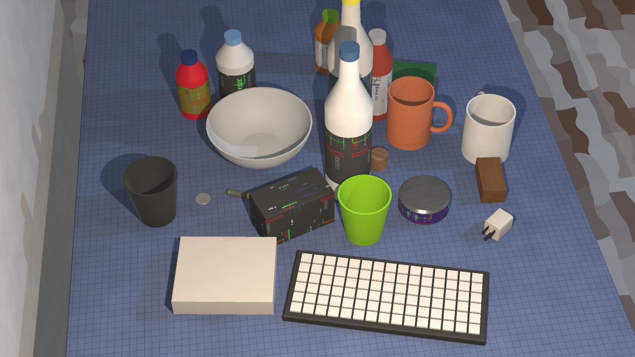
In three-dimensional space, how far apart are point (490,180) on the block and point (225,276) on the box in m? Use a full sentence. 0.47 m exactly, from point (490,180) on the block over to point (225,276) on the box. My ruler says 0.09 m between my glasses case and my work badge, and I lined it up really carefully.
The distance from point (490,180) on the block to point (225,276) on the box is 0.47 m.
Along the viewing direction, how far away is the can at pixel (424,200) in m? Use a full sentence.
Measured from the camera, the can at pixel (424,200) is 1.59 m away.
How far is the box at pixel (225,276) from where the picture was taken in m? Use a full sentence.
The range from the camera to the box at pixel (225,276) is 1.49 m.
